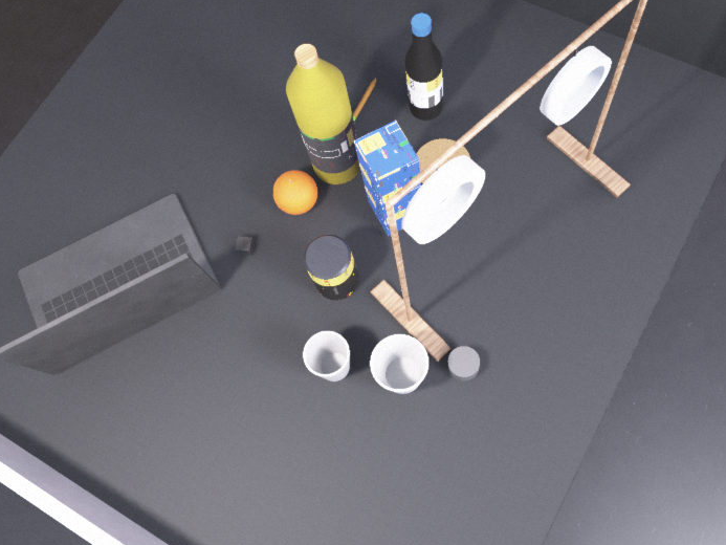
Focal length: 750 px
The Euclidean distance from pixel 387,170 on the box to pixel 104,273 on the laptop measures 21.3 inches.
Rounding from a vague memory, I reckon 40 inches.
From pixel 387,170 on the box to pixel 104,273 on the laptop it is 21.3 inches.
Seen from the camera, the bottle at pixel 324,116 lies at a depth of 43.7 inches.
